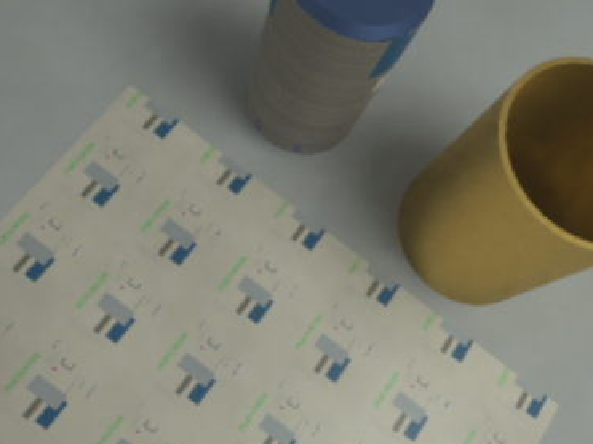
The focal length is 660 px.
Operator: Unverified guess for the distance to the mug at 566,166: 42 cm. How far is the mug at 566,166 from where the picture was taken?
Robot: 35.9 cm
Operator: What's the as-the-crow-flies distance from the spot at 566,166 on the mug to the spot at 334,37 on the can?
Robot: 16.2 cm
